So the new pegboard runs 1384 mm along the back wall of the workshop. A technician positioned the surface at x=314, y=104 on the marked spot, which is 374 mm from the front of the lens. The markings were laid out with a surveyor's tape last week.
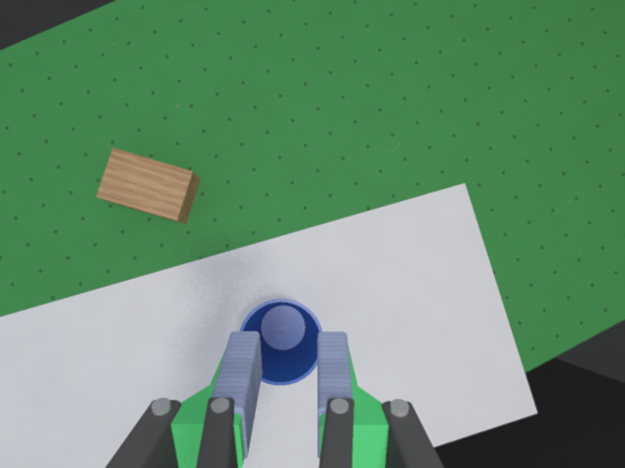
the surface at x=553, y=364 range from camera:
898 mm
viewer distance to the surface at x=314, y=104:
374 mm
